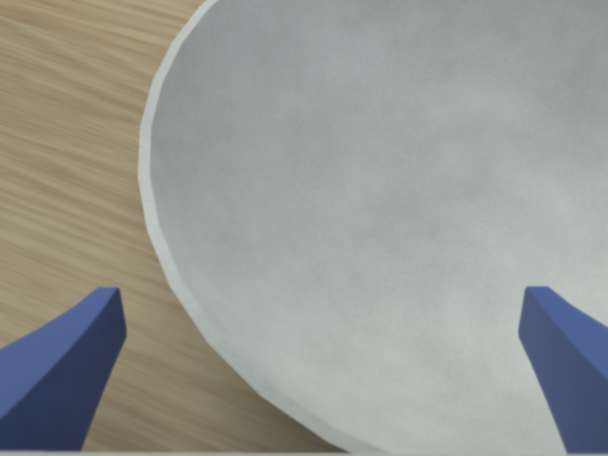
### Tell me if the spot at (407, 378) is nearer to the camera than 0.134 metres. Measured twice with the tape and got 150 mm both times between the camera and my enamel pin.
No

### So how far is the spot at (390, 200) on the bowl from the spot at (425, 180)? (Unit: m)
Approx. 0.016 metres

